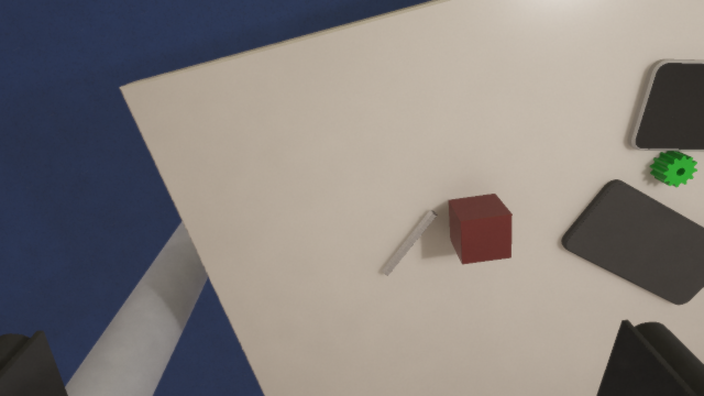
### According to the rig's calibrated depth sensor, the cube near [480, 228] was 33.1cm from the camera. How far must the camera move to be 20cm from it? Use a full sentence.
It works out to 13.1cm.

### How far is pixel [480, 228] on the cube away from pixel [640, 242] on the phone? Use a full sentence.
Between pixel [480, 228] on the cube and pixel [640, 242] on the phone, the distance is 16.3cm.

